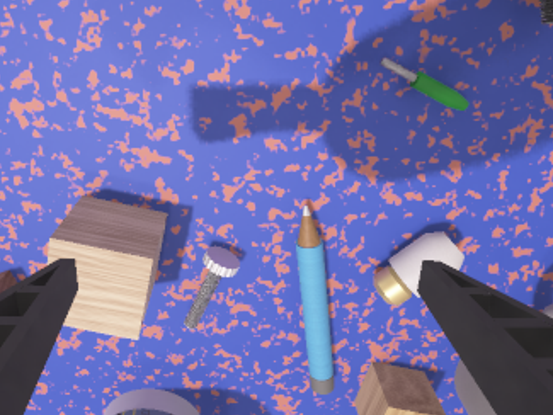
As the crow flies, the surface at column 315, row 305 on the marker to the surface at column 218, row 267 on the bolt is 2.2 inches.
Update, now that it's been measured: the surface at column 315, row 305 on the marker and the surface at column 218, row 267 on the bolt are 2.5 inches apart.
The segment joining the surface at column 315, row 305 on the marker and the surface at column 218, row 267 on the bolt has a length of 2.5 inches.
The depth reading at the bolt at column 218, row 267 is 10.1 inches.
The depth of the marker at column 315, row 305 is 10.9 inches.
